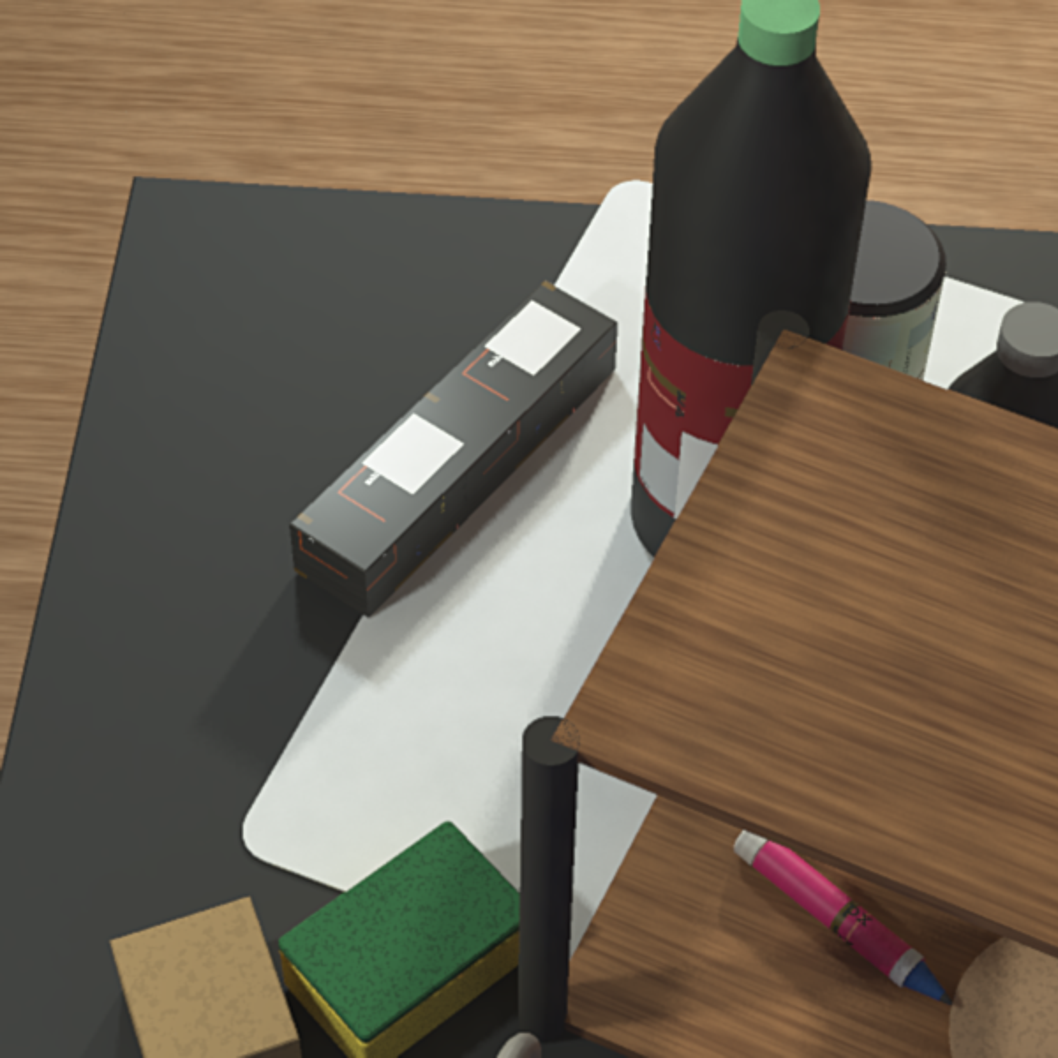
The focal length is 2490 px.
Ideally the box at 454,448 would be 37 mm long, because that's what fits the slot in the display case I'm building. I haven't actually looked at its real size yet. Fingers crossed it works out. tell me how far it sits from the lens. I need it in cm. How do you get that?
Actual size ≈ 19.5 cm
Endpoints: (316, 583), (593, 307)
Apparent size = sqrt((593 - 316)^2 + (583 - 307)^2) = 391 px
Depth = focal length * actual size / apparent size = 2490 * 19.5 / 391 = 124.2 cm
